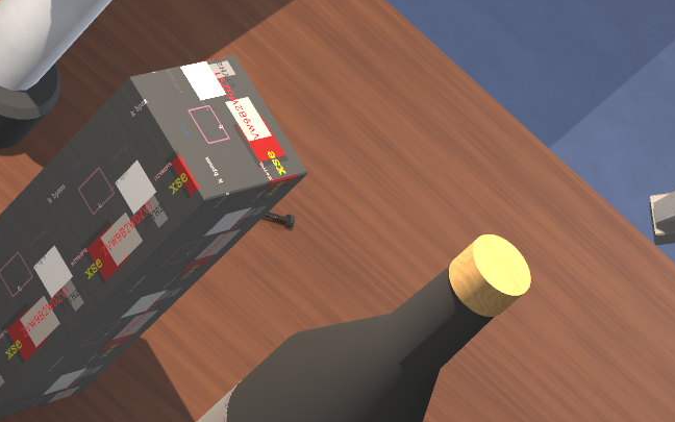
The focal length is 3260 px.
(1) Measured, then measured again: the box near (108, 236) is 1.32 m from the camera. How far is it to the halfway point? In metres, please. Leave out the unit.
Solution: 0.66
